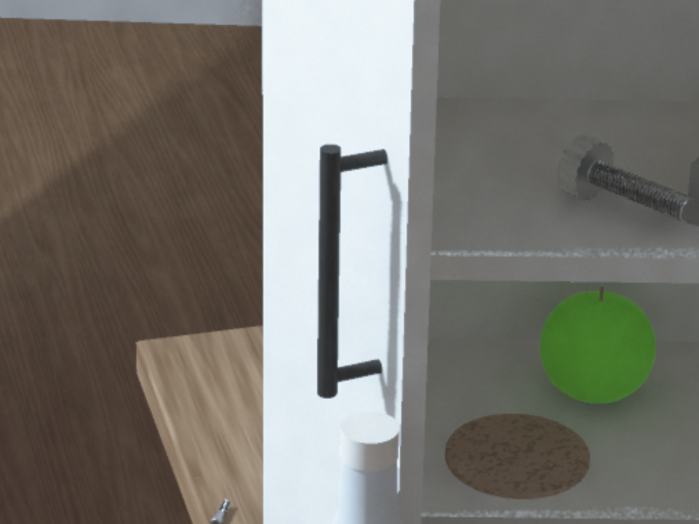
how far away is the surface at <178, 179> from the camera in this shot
That's 12.5 feet.
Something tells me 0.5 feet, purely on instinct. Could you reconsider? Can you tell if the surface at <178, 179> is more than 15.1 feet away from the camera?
No
